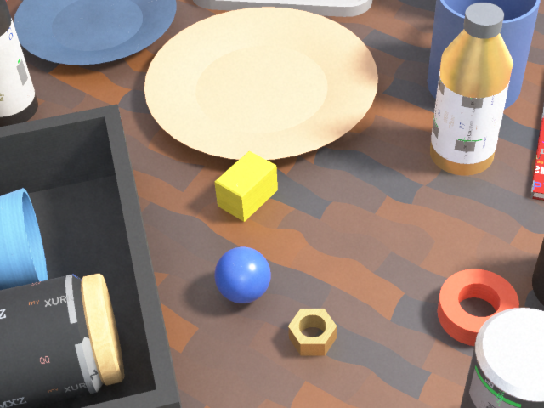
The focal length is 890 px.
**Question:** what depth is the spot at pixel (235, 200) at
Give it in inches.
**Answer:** 29.9

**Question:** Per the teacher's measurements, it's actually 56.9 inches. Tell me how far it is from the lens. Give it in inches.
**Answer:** 56.9

